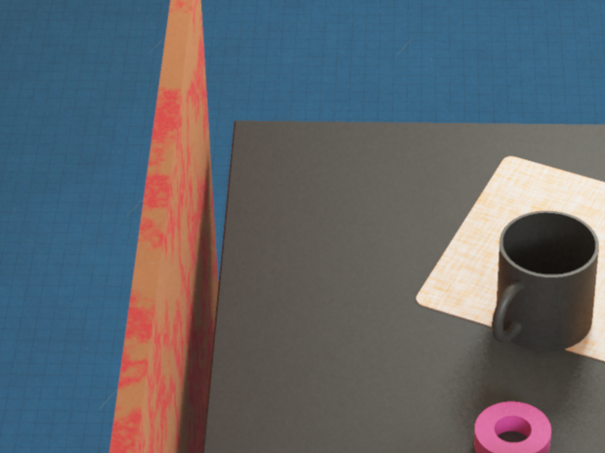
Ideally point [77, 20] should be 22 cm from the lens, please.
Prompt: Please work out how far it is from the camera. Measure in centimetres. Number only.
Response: 349

